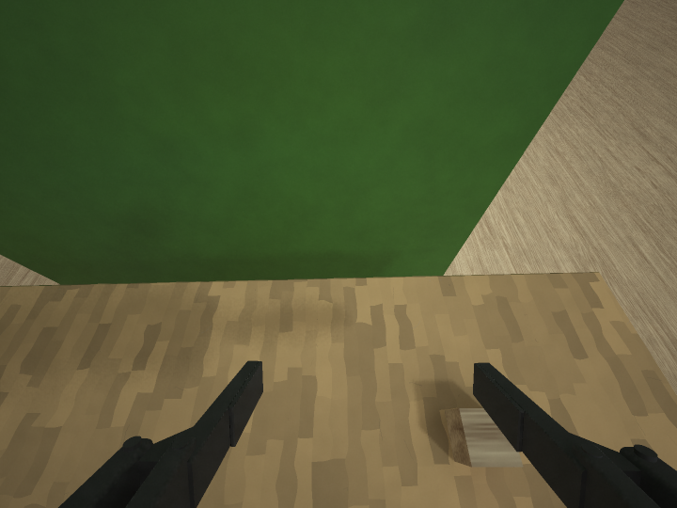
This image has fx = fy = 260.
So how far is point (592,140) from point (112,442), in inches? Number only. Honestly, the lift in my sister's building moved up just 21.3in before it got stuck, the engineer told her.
88.1
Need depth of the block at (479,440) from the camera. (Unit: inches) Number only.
6.8
